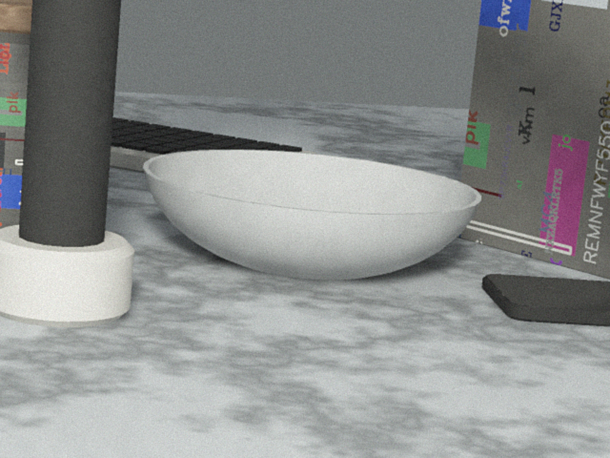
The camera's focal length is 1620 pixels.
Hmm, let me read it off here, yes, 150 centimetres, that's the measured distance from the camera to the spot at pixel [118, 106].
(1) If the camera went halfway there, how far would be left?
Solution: 75 centimetres
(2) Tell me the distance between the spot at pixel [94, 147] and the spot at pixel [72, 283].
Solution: About 6.3 centimetres
